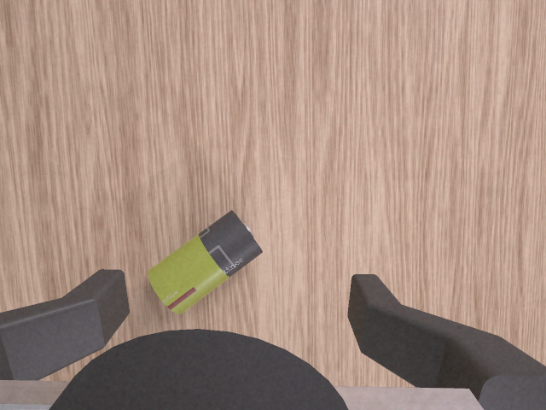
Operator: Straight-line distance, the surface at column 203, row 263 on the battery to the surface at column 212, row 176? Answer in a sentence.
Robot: As the crow flies, the surface at column 203, row 263 on the battery to the surface at column 212, row 176 is 59 mm.
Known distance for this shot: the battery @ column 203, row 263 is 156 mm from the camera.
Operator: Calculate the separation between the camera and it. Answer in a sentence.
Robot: The distance from the camera to the battery @ column 203, row 263 is 156 mm.
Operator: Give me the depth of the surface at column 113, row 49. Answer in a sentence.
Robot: Relative to the camera, the surface at column 113, row 49 sits at a depth of 165 mm.
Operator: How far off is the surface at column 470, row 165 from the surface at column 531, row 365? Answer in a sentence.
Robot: Taking depth into account, the surface at column 531, row 365 and the surface at column 470, row 165 are 204 mm apart.
